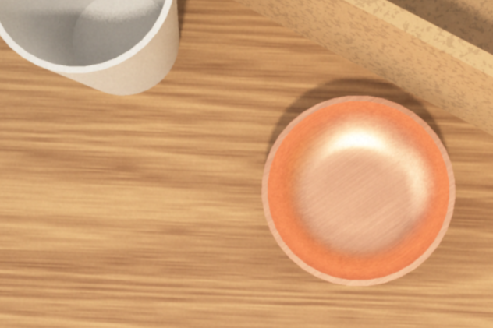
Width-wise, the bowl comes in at 0.1 metres.
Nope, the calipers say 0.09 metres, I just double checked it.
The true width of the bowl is 0.09 metres.
